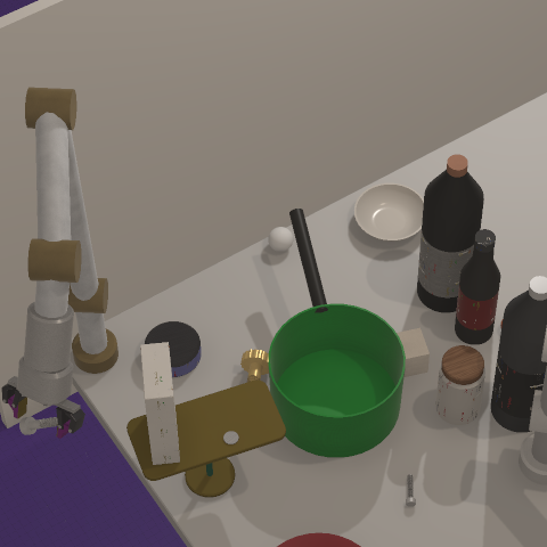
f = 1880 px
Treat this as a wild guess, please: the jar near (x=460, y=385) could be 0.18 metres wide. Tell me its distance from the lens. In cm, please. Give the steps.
True size ~ 6.6 cm
Endpoints: (437, 382), (483, 387)
Size in pixels = sqrt((483 - 437)**2 + (387 - 382)**2) = 46 px
Depth = focal length * true size / size in pixels = 1880 * 6.6 / 46 = 269.7 cm
